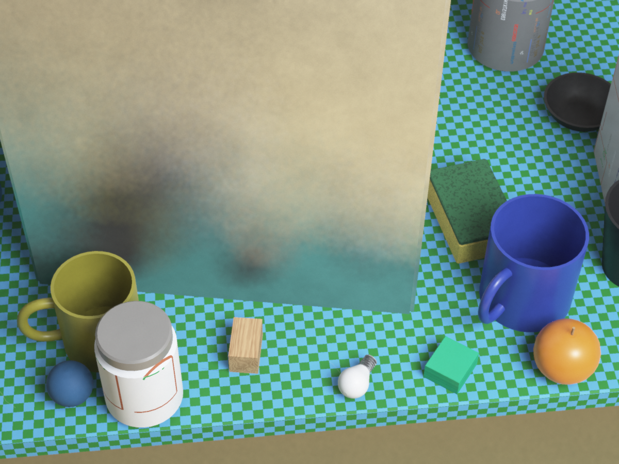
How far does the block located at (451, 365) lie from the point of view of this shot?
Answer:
122.7 cm.
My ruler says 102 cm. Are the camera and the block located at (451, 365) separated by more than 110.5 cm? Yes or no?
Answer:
No.
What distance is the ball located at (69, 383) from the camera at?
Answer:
98.9 cm.
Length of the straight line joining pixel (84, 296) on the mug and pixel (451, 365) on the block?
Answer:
29.6 cm.
